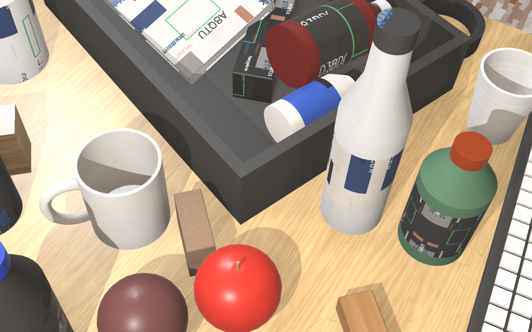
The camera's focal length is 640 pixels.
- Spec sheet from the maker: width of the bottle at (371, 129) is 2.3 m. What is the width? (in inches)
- 2.3 m can't be right. It looks like about 2.3 inches.
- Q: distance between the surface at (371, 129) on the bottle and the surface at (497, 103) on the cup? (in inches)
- 7.9 inches
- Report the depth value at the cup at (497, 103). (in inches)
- 24.5 inches
